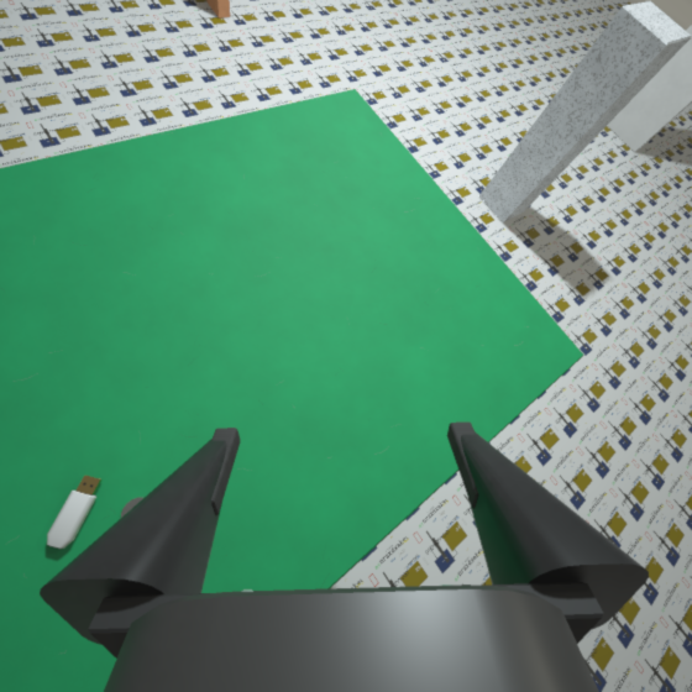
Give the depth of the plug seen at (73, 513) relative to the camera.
257 mm.

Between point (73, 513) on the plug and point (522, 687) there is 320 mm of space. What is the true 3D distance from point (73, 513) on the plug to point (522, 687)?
320 mm.

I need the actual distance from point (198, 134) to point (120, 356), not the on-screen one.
298 mm.

